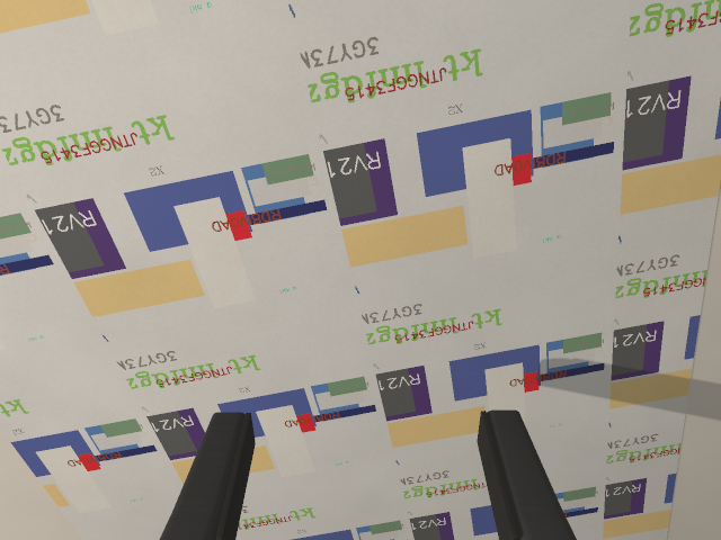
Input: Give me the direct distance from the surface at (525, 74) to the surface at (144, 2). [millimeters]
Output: About 82 mm
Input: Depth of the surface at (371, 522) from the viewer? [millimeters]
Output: About 209 mm
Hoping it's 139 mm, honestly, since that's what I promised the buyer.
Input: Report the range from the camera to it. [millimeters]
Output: About 209 mm
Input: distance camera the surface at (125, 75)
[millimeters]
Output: About 124 mm
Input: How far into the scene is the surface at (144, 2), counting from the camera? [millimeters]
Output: About 117 mm
